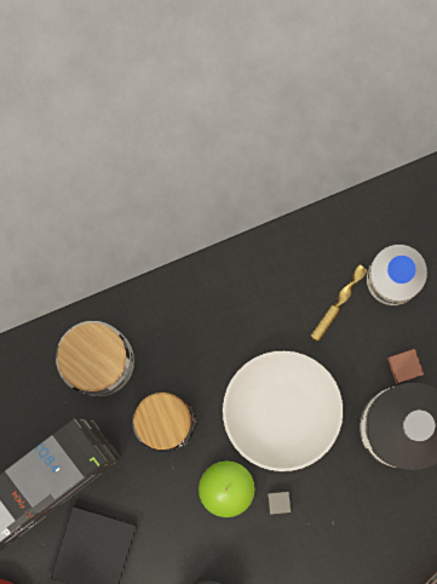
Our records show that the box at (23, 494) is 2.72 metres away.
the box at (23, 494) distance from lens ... 2.72 metres
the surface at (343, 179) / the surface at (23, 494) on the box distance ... 1.44 metres
